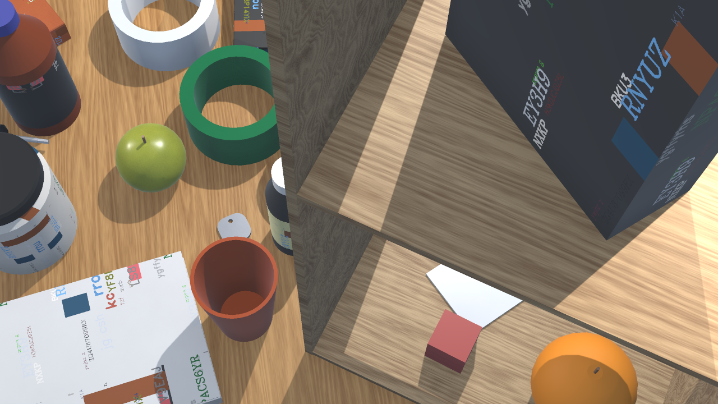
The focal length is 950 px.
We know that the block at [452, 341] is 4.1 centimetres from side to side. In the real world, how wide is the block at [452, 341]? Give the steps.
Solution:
Real size = 4.1 cm (your figure)
So the width is 4.1 cm.
